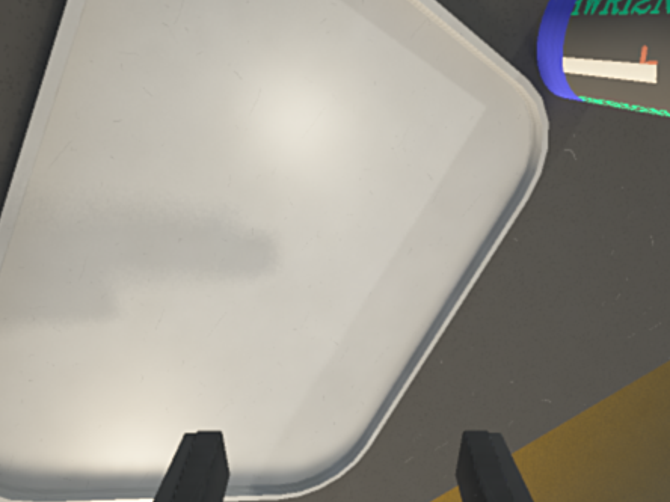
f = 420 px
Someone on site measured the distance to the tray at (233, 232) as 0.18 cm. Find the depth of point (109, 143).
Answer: Approx. 0.15m
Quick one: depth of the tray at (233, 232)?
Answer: 0.18 cm can't be right. It looks like about 0.18m.
